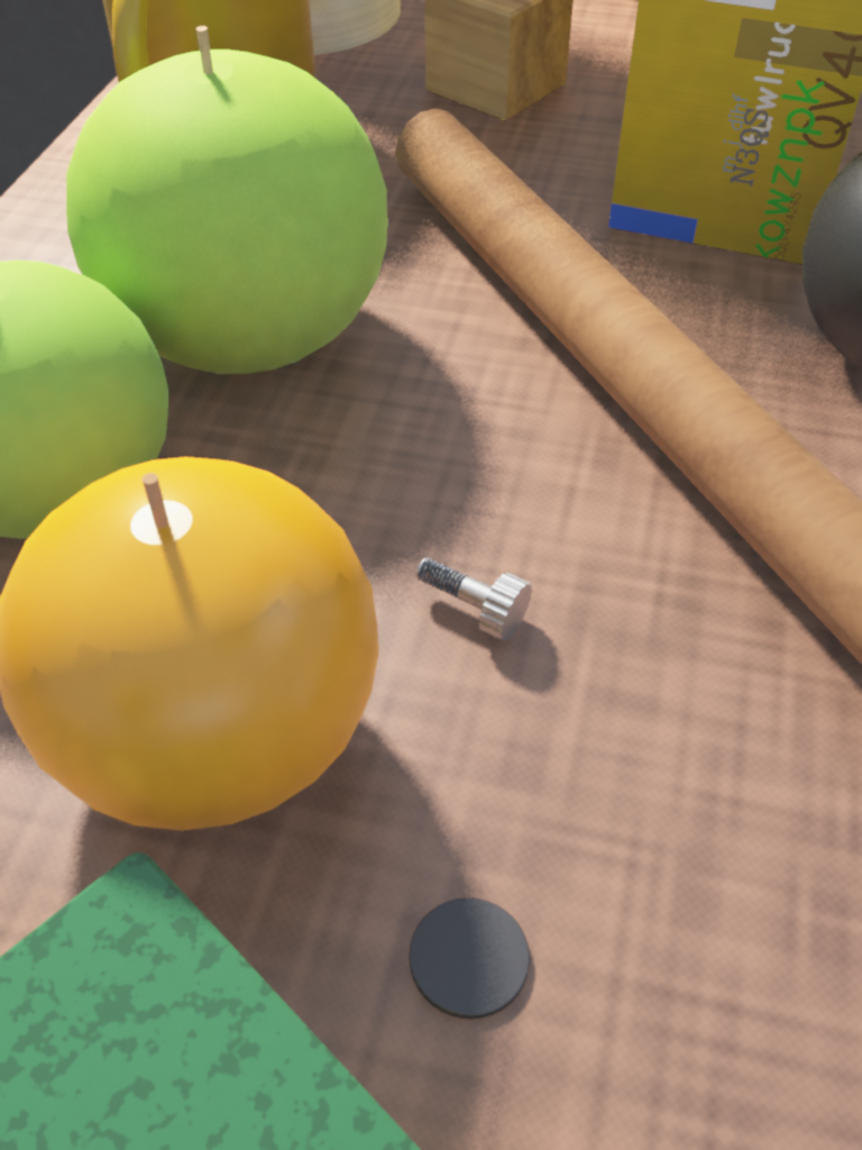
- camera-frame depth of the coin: 20 centimeters
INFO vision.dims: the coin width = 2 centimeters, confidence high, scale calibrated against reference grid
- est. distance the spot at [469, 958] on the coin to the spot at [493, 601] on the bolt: 7 centimeters
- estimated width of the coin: 2 centimeters
